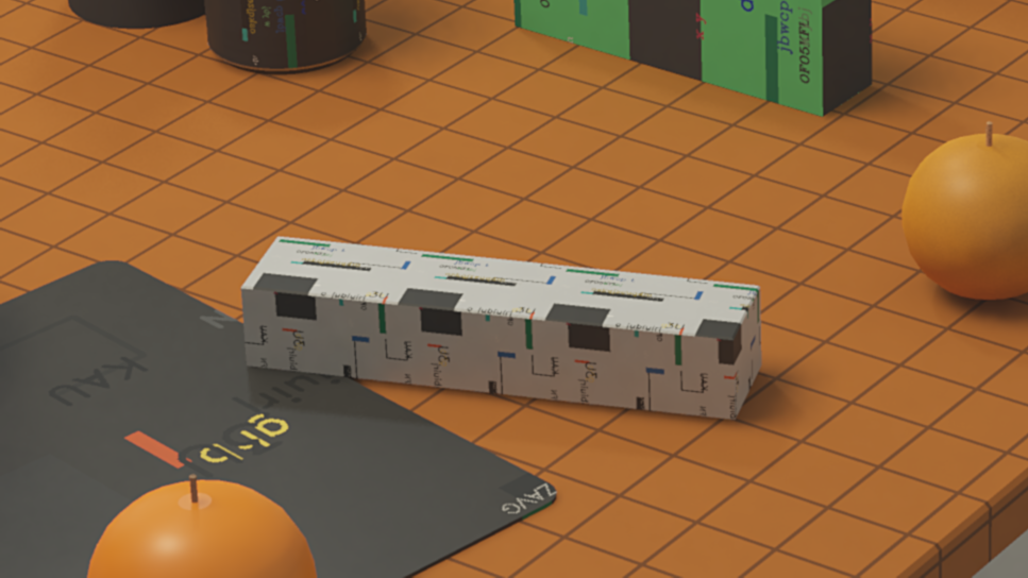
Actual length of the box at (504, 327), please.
approx. 21 centimeters
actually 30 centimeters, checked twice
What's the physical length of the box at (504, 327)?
30 centimeters
